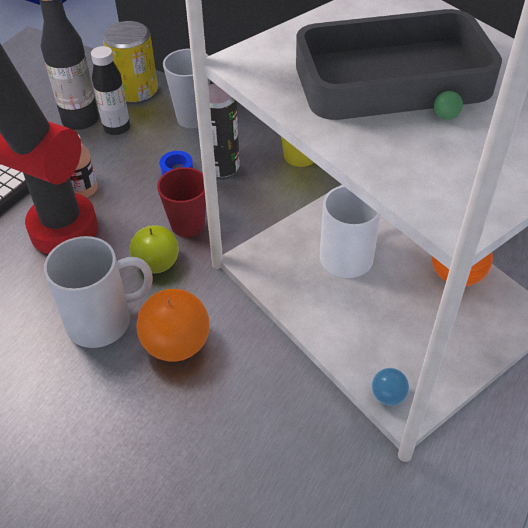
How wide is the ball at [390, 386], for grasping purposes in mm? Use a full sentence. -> The ball at [390, 386] measures 39 millimeters across.
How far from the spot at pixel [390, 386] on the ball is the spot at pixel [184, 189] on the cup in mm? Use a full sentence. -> The distance from the spot at pixel [184, 189] on the cup to the spot at pixel [390, 386] on the ball is 393 millimeters.
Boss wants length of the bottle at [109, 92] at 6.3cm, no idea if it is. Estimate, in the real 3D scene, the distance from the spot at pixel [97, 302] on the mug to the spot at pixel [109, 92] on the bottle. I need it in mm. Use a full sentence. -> From the spot at pixel [97, 302] on the mug to the spot at pixel [109, 92] on the bottle it is 391 millimeters.
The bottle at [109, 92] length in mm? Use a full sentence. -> The longest visible dimension of the bottle at [109, 92] is 140 millimeters.
